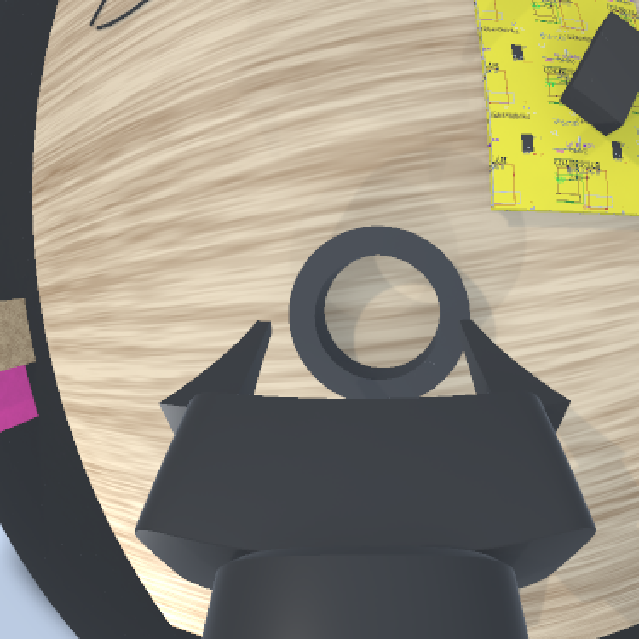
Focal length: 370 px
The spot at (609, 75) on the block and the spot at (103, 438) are 20.9 inches apart.
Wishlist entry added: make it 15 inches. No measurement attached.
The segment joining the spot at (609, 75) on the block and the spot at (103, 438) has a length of 20.9 inches.
